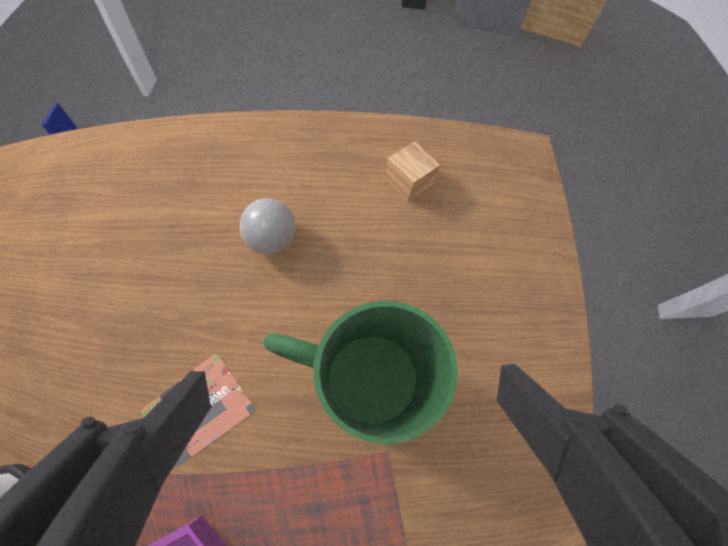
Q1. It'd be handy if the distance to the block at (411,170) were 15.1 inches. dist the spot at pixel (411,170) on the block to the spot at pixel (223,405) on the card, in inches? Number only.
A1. 9.3

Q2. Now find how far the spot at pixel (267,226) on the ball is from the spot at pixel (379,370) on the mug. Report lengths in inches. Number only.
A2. 5.2

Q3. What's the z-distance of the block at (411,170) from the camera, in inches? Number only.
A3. 11.4

